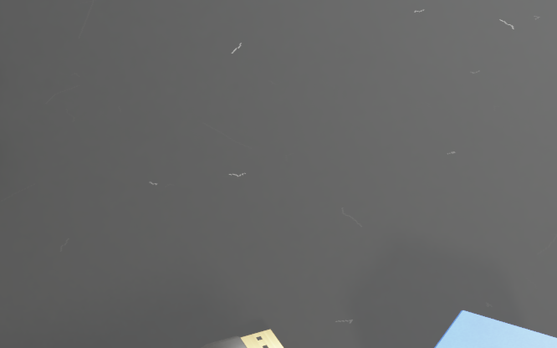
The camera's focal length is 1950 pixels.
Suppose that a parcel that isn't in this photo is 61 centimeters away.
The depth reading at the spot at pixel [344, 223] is 73.5 centimeters.
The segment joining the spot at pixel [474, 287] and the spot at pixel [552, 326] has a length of 3.5 centimeters.
